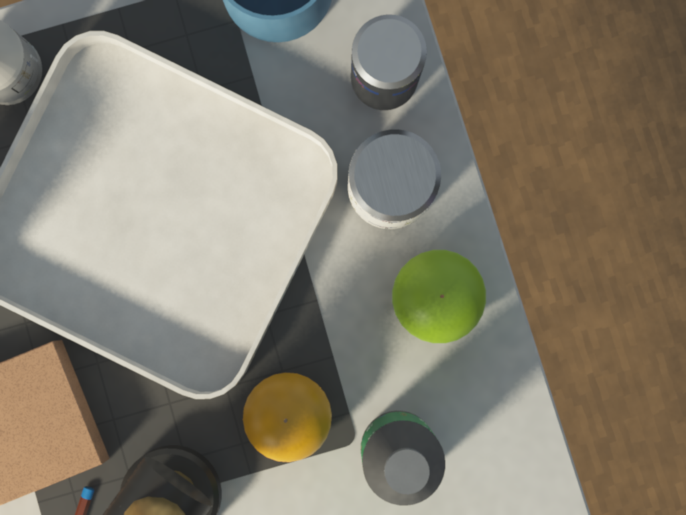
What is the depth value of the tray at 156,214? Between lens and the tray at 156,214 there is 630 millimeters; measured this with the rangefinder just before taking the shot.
630 millimeters
